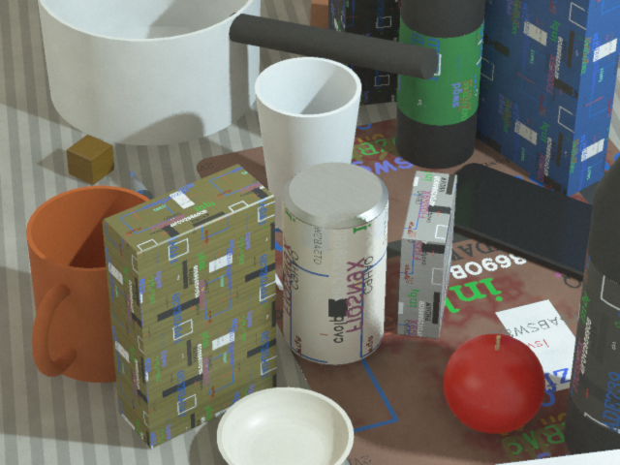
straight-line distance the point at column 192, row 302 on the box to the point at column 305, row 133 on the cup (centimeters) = 19
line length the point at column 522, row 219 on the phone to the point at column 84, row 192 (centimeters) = 32
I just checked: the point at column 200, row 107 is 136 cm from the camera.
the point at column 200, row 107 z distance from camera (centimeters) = 136
